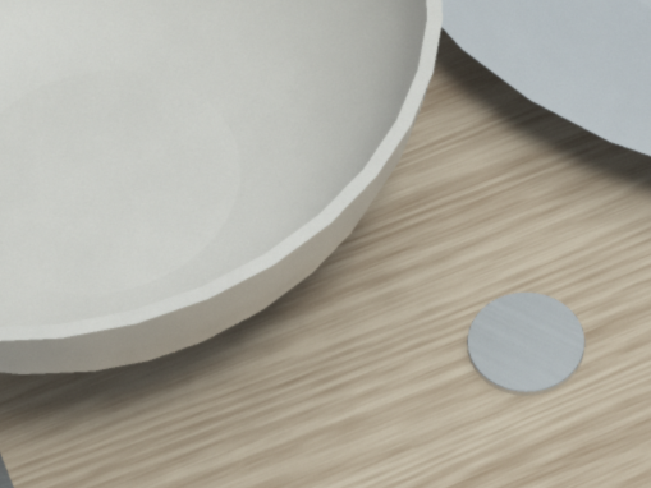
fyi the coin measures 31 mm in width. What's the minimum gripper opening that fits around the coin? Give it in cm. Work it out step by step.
True size = 3.1 cm (your figure)
Answer: 3.1 cm
